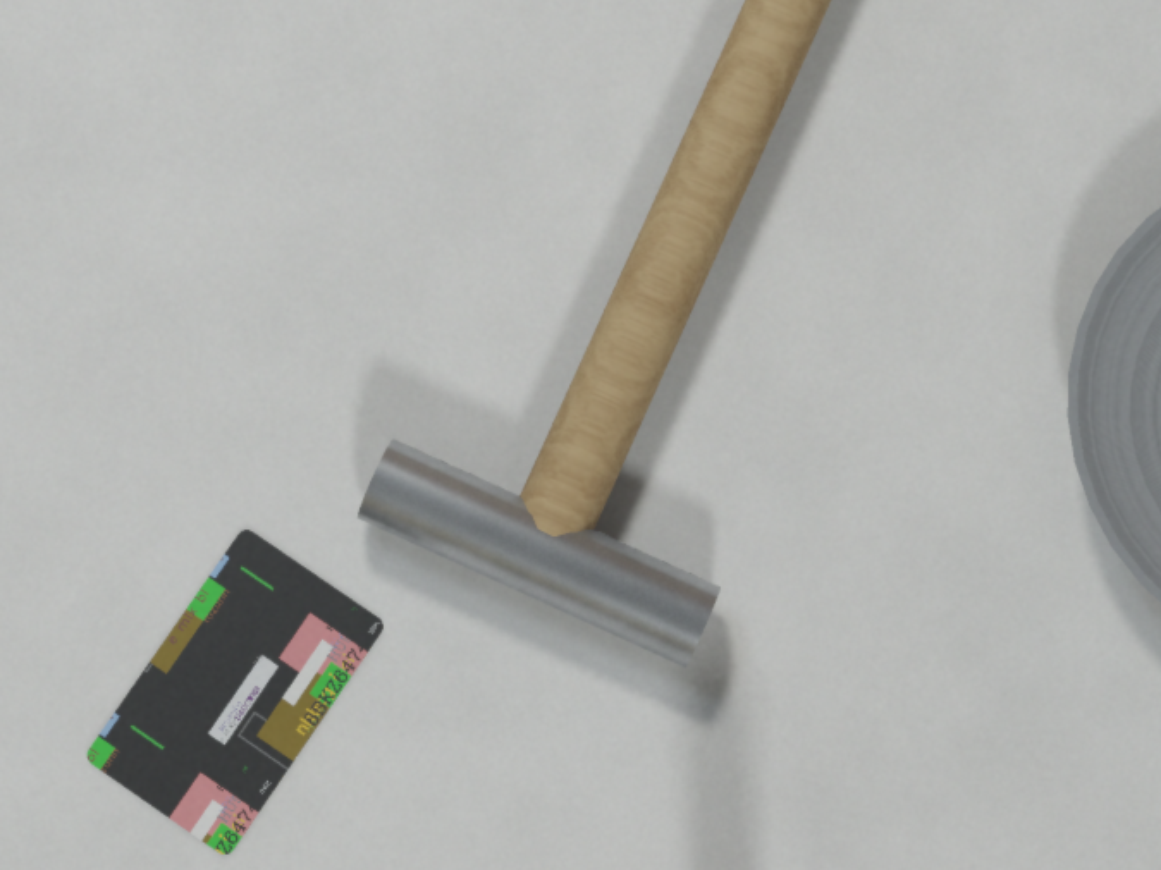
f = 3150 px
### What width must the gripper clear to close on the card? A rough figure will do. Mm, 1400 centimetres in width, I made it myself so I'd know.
About 5 centimetres, going by the photo. Is 1400 centimetres a typo?

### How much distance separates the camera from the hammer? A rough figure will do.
97 centimetres

